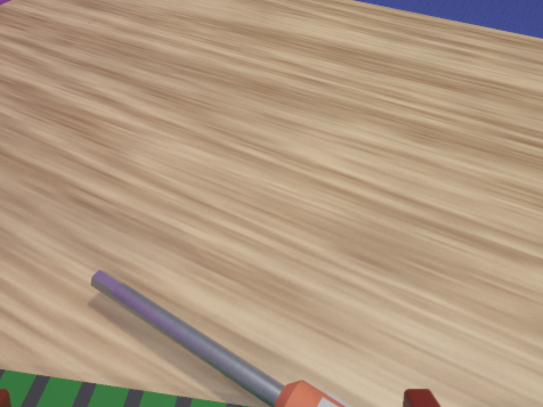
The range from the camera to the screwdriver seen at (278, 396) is 11.3 centimetres.
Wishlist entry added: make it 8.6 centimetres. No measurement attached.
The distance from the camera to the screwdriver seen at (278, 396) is 11.3 centimetres.
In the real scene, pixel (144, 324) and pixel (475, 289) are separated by 11.2 centimetres, point to point.
